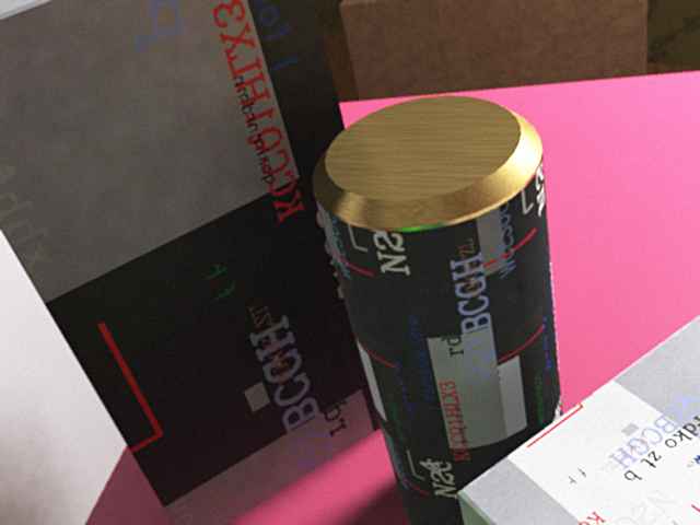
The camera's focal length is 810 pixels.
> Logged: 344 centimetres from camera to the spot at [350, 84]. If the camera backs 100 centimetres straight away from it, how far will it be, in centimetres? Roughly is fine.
That comes to 444 centimetres.
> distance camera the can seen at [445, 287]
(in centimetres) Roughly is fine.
Depth: 22 centimetres.
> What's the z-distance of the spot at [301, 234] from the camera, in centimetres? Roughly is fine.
30 centimetres.
